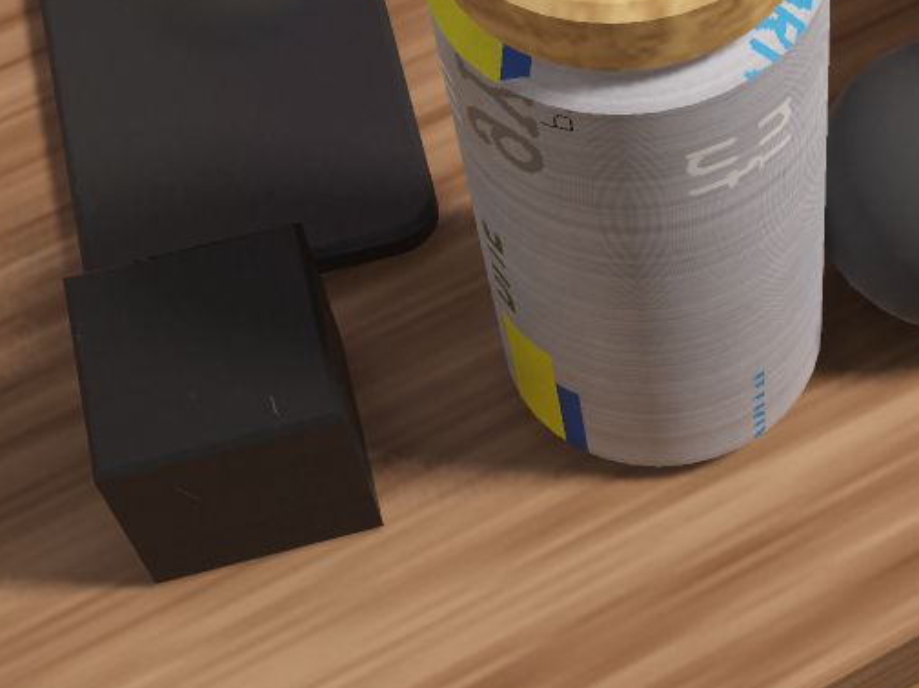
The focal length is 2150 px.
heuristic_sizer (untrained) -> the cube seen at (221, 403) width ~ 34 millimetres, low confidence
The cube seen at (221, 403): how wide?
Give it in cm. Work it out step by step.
Distance from the camera ~ 38.5 cm
Endpoints: (87, 436), (347, 374)
Size in pixels = sqrt((347 - 87)**2 + (436 - 374)**2) = 267 px
Physical size = distance from the camera * size in pixels / focal length = 38.5 * 267 / 2150 = 4.8 cm
